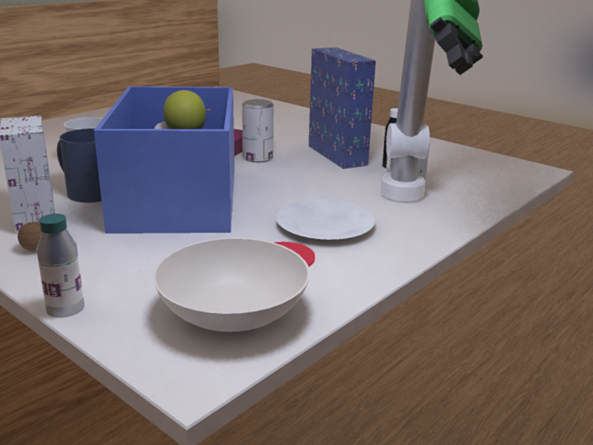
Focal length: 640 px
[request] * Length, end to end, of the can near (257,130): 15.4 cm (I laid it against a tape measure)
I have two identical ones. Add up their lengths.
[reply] 30.8 cm
